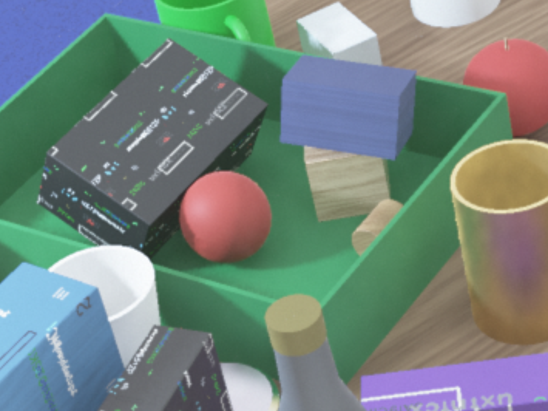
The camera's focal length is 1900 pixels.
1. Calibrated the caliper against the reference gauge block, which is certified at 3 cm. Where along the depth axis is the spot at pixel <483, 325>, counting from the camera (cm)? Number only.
129
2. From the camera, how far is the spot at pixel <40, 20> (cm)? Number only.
317
